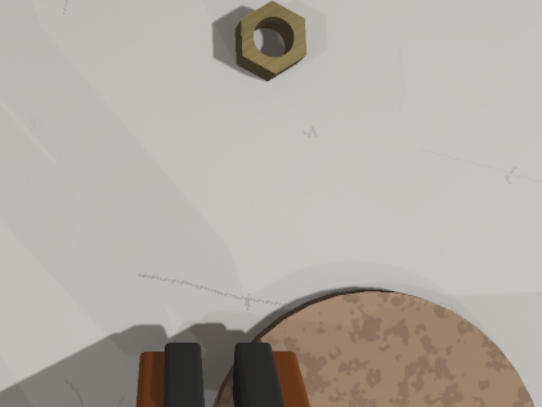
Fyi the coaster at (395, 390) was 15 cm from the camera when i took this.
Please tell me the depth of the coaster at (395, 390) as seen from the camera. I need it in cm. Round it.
15
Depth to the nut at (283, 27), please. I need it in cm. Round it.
14
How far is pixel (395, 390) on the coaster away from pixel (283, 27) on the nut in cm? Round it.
10
